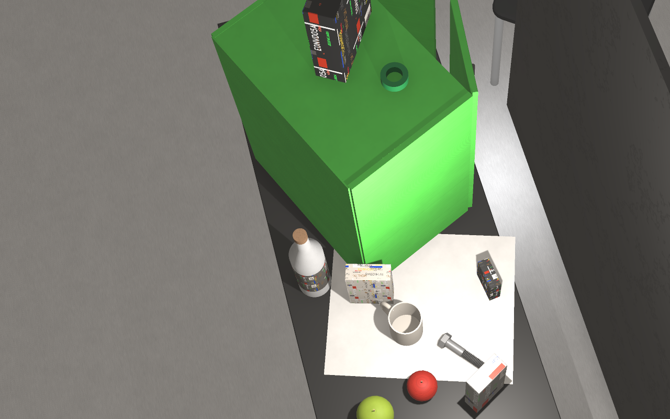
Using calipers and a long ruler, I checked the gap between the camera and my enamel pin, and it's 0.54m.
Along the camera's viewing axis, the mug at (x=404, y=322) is 2.62m out.
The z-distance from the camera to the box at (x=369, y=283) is 2.51m.
